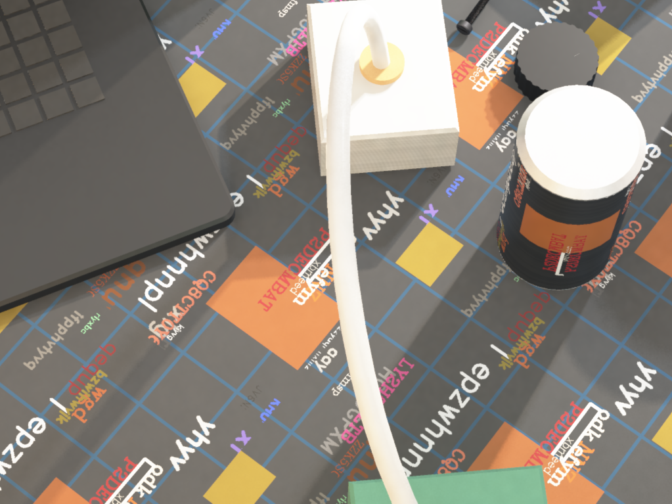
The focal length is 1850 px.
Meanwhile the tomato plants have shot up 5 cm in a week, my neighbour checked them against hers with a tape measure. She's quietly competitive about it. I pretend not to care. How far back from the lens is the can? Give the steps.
True size ≈ 6.4 cm
Edges: (508, 175), (630, 200)
Apparent size = √((630 - 508)² + (200 - 175)²) = 125 px
Distance from the camera = focal length × true size / apparent size = 1850 × 6.4 / 125 = 94.7 cm
